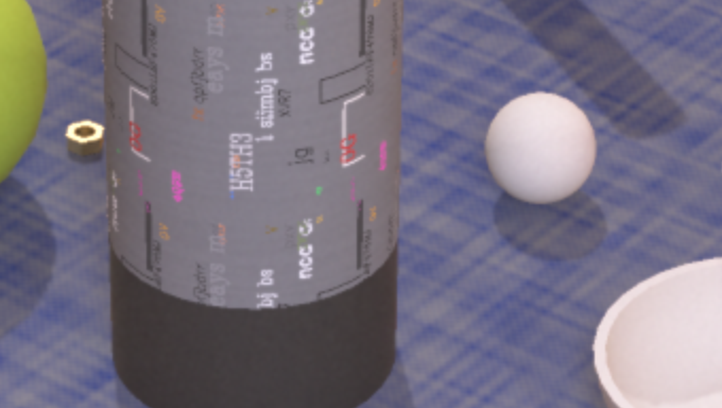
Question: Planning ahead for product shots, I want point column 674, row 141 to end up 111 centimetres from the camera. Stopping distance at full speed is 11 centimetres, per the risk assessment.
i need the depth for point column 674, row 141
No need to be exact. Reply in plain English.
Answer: 118 centimetres, roughly.

